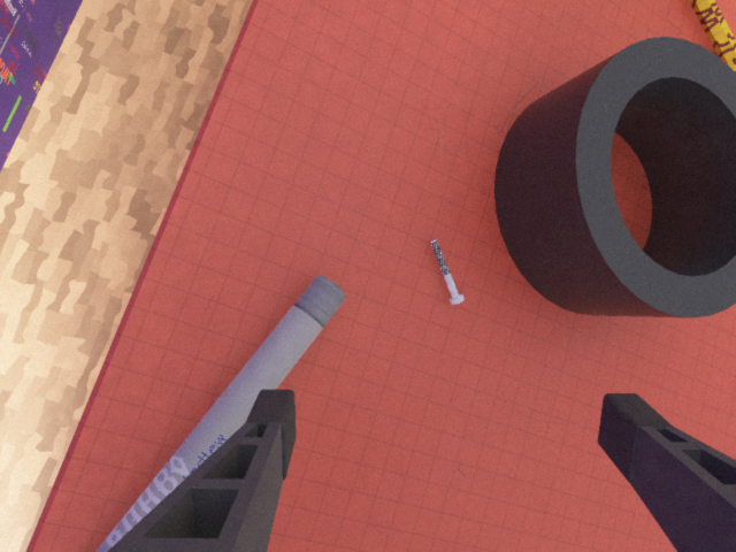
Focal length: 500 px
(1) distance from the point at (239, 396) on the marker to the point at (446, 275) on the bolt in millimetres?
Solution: Roughly 92 mm.
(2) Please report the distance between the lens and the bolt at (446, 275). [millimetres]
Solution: Roughly 202 mm from the viewpoint.
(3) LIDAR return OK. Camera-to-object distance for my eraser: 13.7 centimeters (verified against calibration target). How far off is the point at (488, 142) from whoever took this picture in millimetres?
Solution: Roughly 218 mm from the viewpoint.
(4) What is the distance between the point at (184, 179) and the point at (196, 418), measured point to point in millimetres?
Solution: Straight line: 81 mm.
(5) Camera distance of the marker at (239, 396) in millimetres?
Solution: 164 mm or so.
